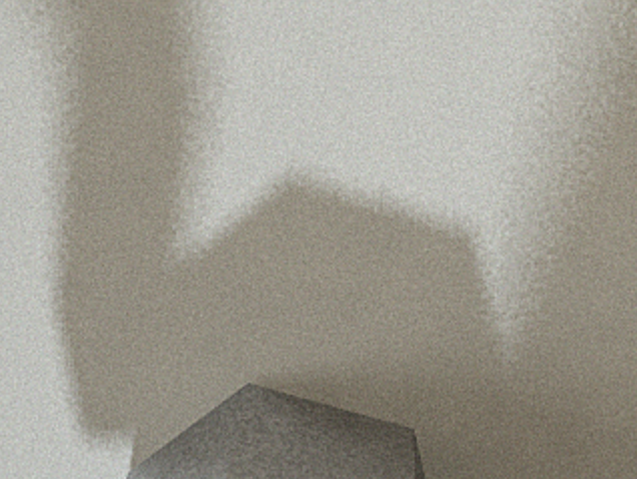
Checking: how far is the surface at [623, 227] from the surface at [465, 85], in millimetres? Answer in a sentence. A string stretched from the surface at [623, 227] to the surface at [465, 85] would measure 22 mm.
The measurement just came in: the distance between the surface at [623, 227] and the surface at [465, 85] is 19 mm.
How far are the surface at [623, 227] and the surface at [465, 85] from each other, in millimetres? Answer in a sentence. From the surface at [623, 227] to the surface at [465, 85] it is 19 mm.
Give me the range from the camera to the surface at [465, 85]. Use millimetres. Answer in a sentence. The distance between the lens and the surface at [465, 85] is 80 mm.
